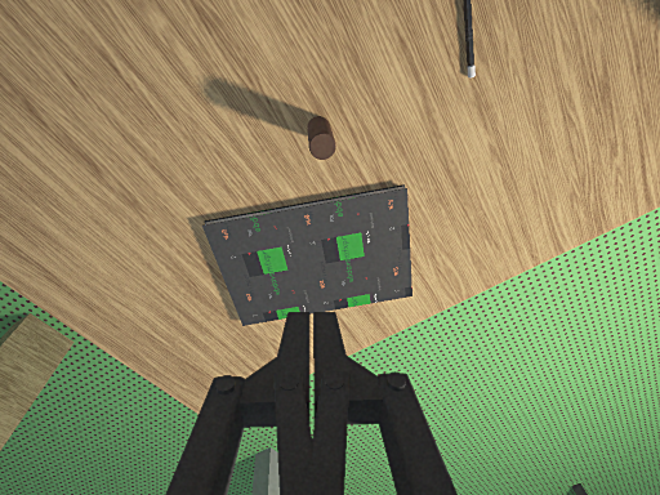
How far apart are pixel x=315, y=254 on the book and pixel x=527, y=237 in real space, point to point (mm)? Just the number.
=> 270
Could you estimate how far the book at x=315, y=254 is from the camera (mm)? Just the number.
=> 436
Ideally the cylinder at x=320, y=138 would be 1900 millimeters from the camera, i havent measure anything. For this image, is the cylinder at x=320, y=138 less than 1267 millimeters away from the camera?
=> yes
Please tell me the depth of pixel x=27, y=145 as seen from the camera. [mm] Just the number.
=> 355
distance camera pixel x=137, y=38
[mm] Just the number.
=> 315
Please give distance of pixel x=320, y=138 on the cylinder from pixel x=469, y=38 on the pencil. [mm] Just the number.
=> 166
